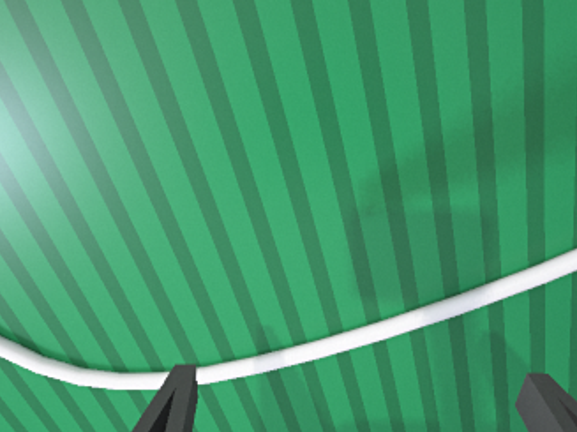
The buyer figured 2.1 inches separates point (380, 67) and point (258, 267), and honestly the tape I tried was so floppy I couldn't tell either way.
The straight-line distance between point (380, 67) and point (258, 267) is 2.5 inches.
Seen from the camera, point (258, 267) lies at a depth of 5.6 inches.
